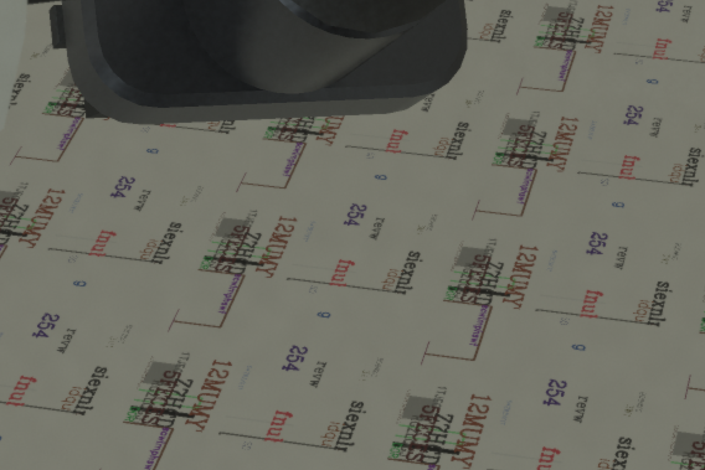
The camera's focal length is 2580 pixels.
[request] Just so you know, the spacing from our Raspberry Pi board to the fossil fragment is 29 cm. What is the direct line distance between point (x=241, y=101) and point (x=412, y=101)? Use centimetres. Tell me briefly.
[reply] The straight-line distance between point (x=241, y=101) and point (x=412, y=101) is 5 cm.
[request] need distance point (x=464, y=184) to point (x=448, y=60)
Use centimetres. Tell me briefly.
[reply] The straight-line distance between point (x=464, y=184) and point (x=448, y=60) is 188.9 cm.
